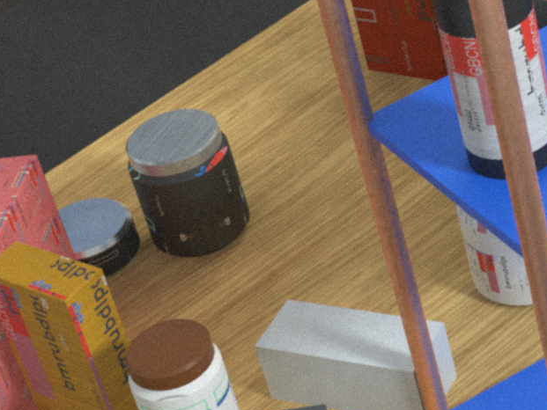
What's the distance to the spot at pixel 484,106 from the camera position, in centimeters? The camera is 108.5 cm from the spot at pixel 484,106.
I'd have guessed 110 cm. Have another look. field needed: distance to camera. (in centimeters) Roughly 108.5 cm from the viewpoint.
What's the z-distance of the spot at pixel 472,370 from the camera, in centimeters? The spot at pixel 472,370 sits about 139.3 cm away.
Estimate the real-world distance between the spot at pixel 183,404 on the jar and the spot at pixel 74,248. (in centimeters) 36.5 cm
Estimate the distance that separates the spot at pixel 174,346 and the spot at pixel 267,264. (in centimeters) roughly 31.1 cm
